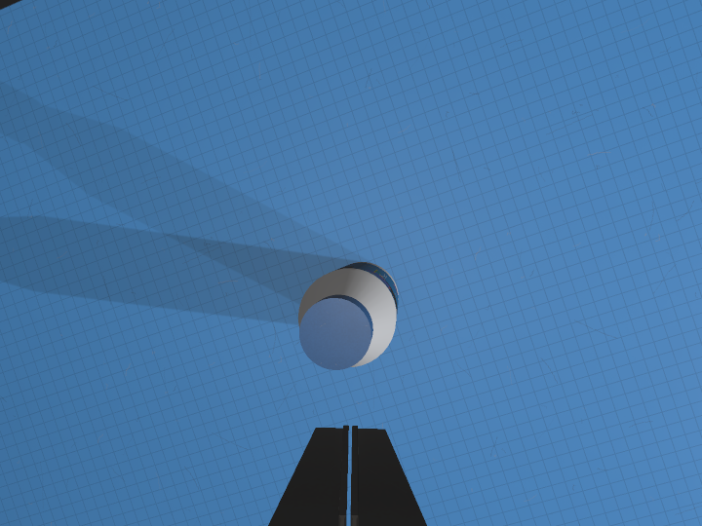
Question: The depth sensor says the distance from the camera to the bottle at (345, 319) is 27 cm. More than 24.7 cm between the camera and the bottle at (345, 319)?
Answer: Yep.

